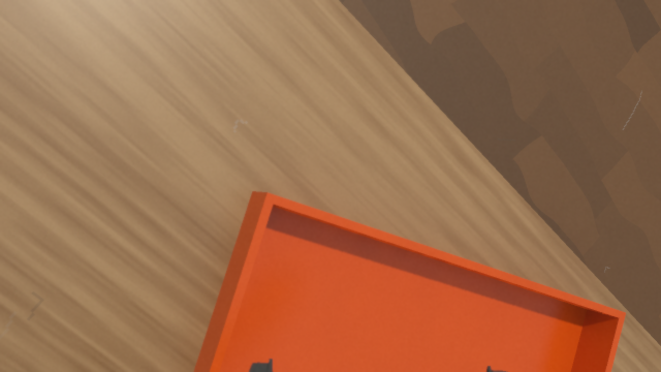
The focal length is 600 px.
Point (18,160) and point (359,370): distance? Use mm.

around 121 millimetres

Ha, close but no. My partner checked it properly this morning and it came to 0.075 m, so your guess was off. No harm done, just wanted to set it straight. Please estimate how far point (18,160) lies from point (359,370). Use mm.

75 millimetres

